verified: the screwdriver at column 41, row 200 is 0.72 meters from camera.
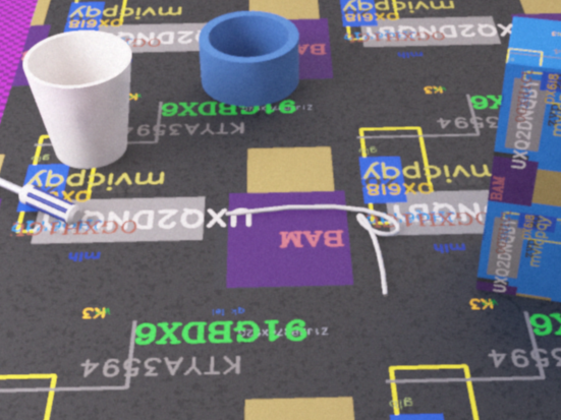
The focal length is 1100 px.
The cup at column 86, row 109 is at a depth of 0.727 meters.
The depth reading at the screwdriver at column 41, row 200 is 0.72 meters.
